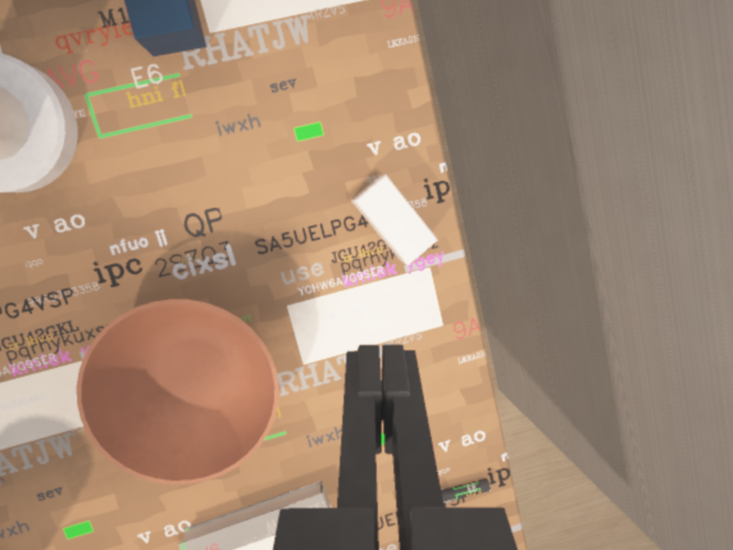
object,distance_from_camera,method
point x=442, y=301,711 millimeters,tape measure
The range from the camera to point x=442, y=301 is 711 millimeters.
